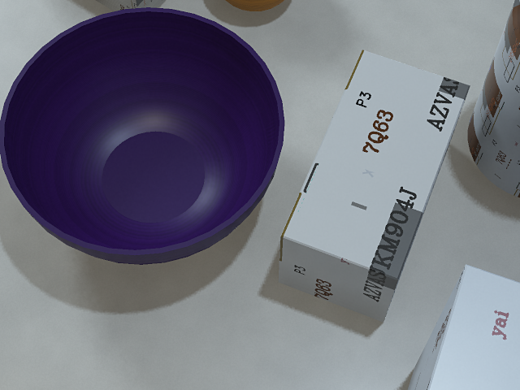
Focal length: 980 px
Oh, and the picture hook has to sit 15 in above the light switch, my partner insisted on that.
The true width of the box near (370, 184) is 2.6 in.
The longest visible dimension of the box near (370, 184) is 5.7 in.
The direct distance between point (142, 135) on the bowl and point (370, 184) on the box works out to 6.5 in.
